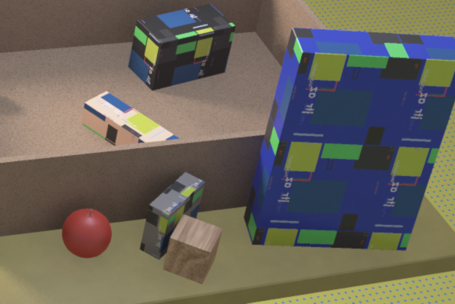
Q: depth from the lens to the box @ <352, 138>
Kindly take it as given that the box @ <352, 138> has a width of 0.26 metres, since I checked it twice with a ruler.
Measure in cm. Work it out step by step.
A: True size = 26.0 cm (as stated)
Edge pixels: (269, 119), (434, 161)
Apparent size = √((434 − 269)² + (161 − 119)²) = 170 px
Focal length ≈ 1620 px
Depth = focal length × true size ÷ apparent size = 1620 × 26.0 ÷ 170 = 247.8 cm
